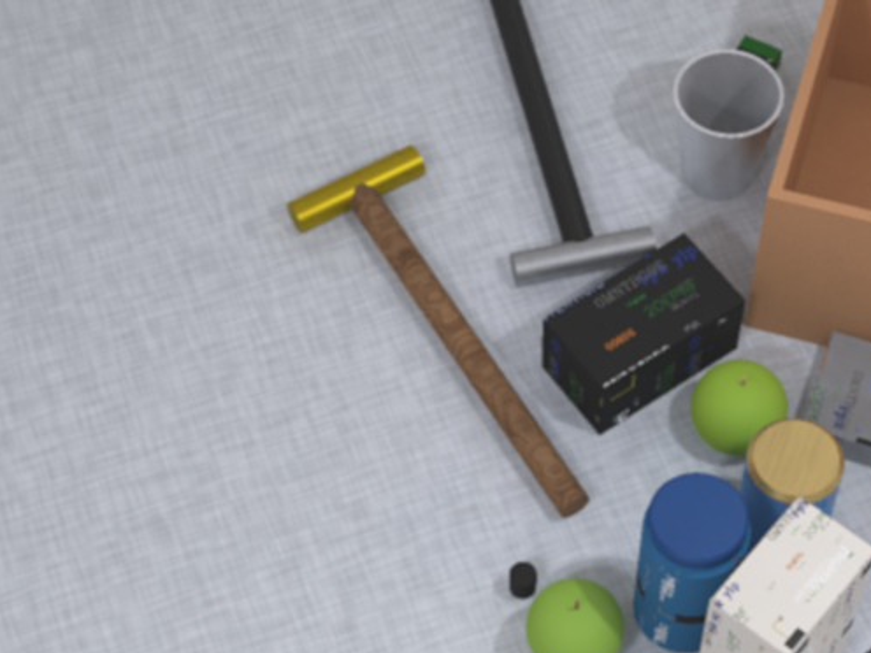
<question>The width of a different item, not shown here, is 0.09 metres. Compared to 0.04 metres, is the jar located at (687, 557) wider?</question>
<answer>yes</answer>
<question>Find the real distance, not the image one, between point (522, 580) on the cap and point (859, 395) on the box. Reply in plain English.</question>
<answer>I'd say 0.29 metres.</answer>
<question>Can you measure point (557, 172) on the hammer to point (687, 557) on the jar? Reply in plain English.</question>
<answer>Around 0.42 metres.</answer>
